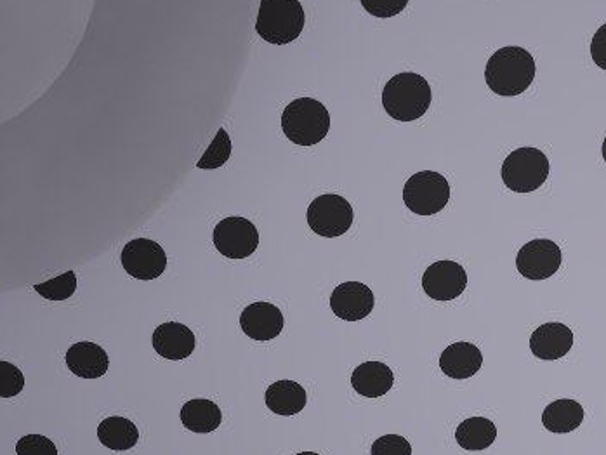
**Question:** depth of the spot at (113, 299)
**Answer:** 29.7 centimeters

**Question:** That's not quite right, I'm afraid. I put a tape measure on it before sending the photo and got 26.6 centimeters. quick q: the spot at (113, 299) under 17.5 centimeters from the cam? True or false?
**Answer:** False

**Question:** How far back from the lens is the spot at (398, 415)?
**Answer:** 28.1 centimeters

